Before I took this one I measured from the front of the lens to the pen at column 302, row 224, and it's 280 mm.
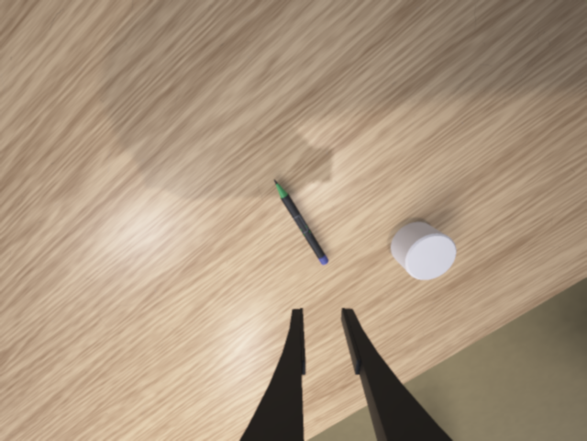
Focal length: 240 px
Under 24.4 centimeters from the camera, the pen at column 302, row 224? No
